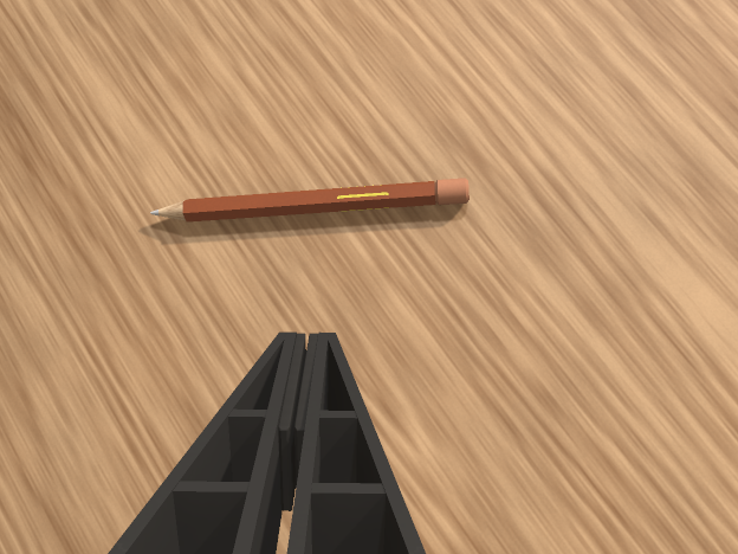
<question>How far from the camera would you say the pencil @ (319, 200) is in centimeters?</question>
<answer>23.3 centimeters</answer>
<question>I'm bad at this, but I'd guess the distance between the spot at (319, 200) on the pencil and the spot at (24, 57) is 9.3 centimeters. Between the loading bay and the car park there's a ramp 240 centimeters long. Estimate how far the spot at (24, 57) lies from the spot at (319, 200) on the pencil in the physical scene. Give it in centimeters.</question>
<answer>13.9 centimeters</answer>
